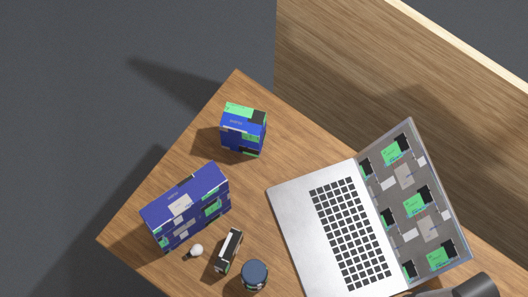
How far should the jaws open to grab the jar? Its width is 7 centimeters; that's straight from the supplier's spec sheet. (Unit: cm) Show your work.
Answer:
True span = 7.0 cm, as given
Answer: 7.0 cm
